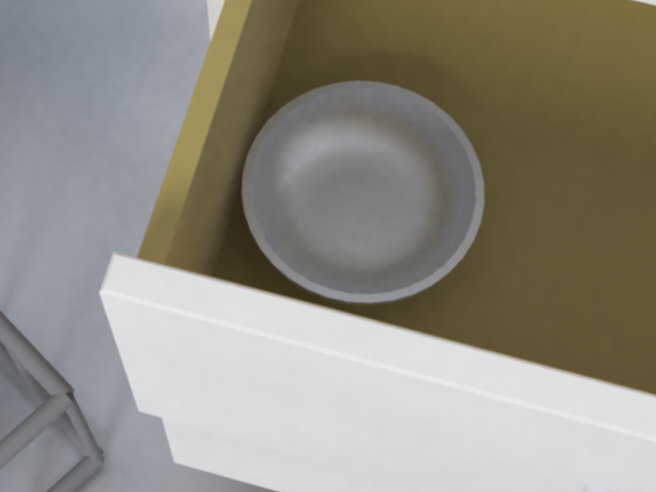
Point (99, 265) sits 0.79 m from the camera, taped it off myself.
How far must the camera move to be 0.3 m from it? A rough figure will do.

0.49 m

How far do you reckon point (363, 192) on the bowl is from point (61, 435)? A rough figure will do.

0.32 m

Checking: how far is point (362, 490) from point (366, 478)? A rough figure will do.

0.02 m

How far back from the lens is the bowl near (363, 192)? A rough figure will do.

0.51 m

